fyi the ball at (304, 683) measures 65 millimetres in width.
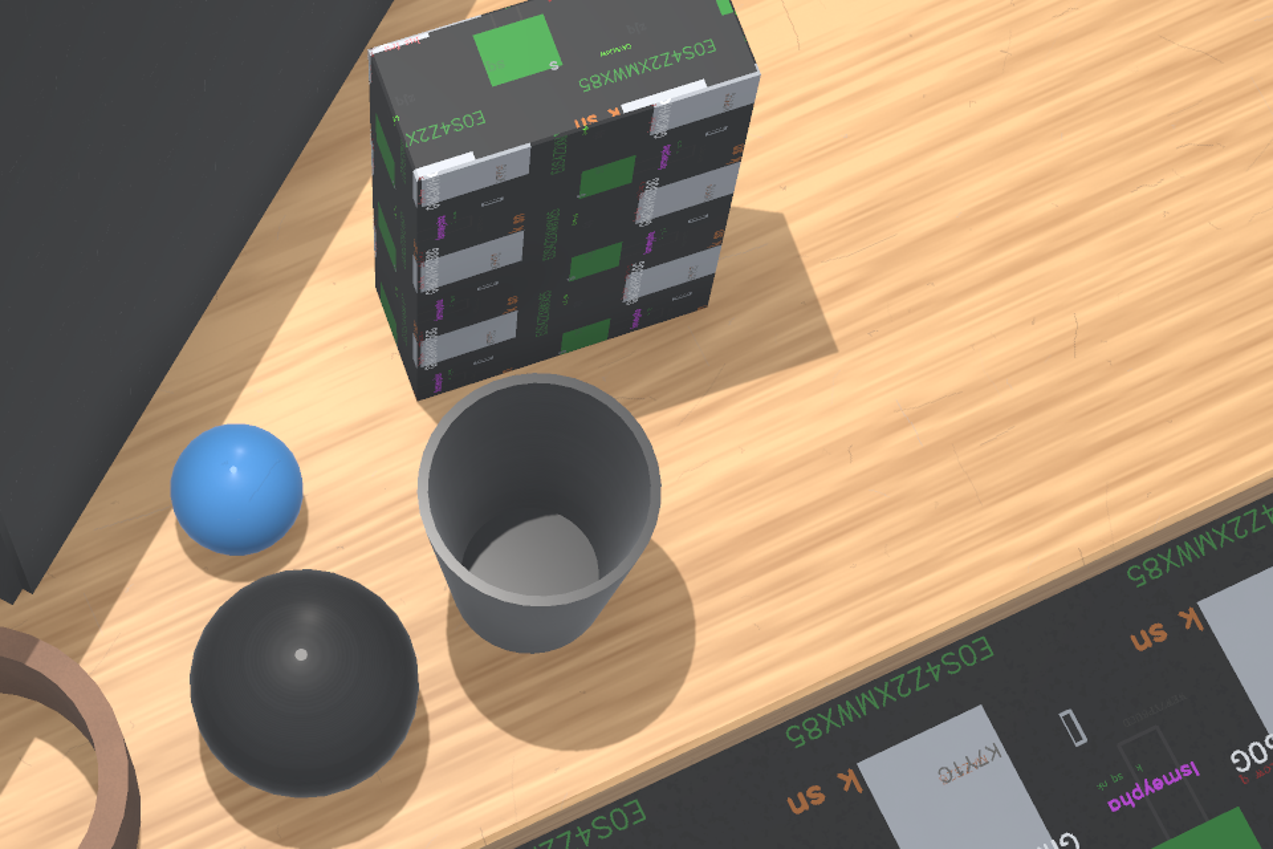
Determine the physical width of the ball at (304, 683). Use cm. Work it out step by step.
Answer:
True span = 6.5 cm, as given
No estimate is needed, so the answer is 6.5 cm.
